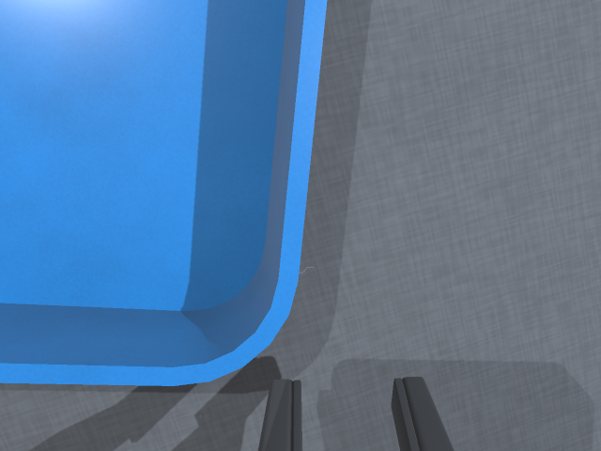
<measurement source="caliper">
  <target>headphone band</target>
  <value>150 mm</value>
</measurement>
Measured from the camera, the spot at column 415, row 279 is 163 mm away.
